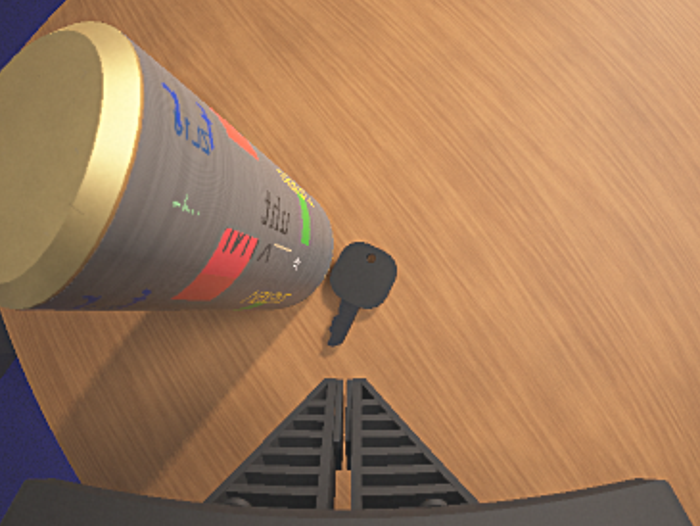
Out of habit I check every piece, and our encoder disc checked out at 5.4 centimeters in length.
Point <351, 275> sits 17.7 centimeters from the camera.
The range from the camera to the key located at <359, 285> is 17.6 centimeters.
